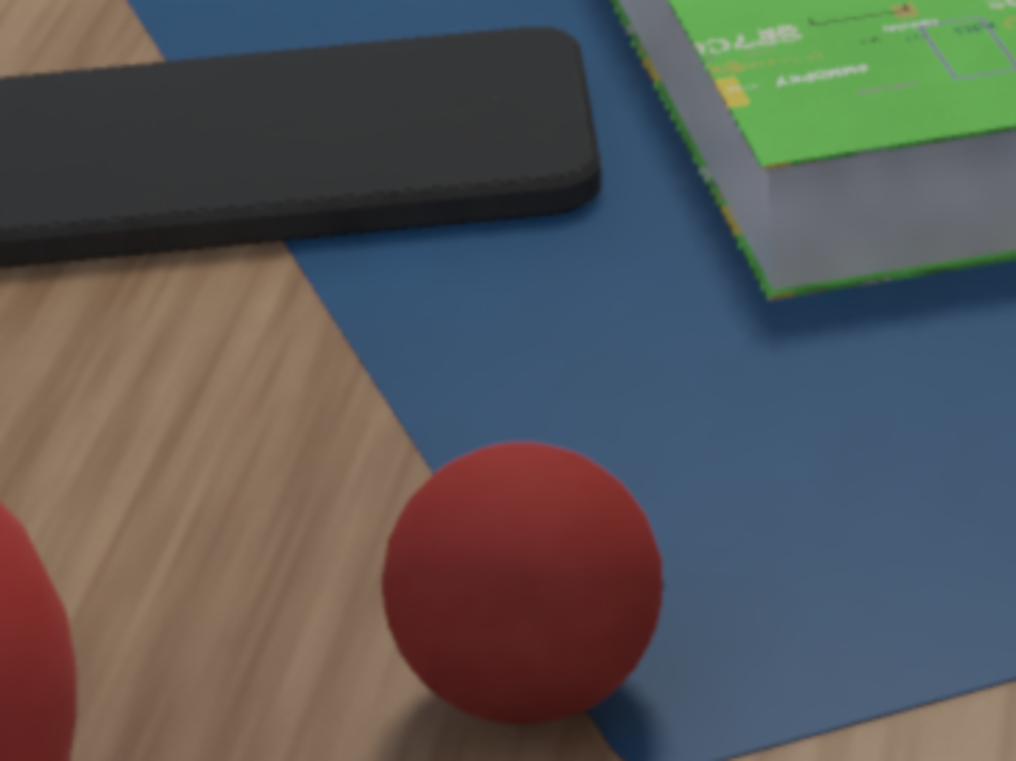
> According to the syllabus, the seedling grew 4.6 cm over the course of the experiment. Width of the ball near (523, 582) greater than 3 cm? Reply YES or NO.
YES
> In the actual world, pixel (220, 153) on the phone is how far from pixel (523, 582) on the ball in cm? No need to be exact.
approximately 21 cm
